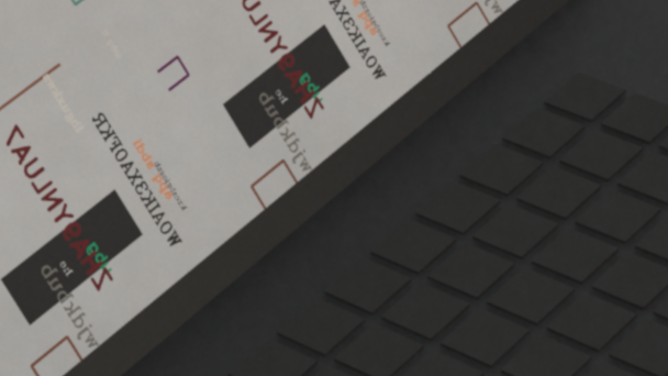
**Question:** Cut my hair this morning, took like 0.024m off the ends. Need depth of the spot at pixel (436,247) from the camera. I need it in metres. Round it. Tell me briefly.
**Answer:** Its depth is about 0.83m.

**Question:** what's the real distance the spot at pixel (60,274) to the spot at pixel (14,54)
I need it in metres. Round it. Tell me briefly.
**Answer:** Roughly 0.06m in a straight line.

